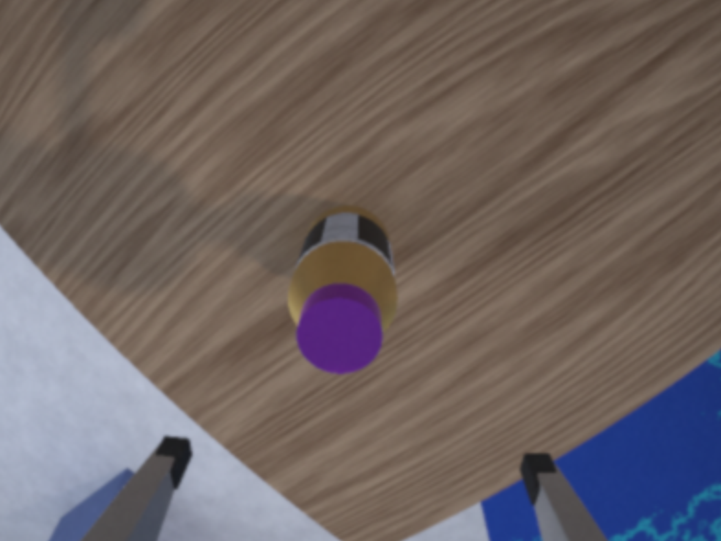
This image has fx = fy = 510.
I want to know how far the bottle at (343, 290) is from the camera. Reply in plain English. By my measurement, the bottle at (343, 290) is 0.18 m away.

0.18 m.

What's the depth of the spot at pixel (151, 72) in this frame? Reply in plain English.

The depth is 0.236 m.

